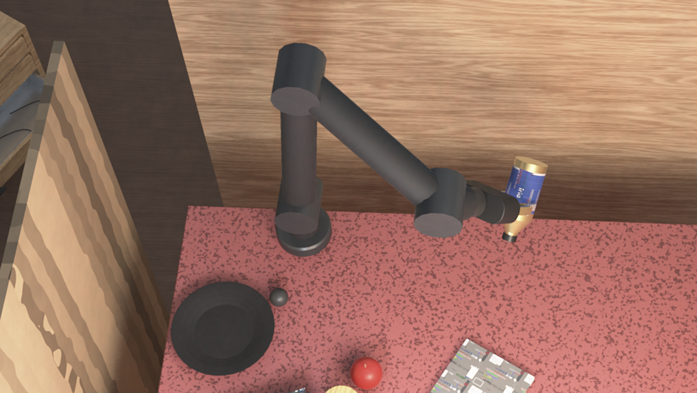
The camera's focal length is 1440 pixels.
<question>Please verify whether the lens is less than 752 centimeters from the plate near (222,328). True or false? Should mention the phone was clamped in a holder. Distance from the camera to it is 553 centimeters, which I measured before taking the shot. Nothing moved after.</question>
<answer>True</answer>
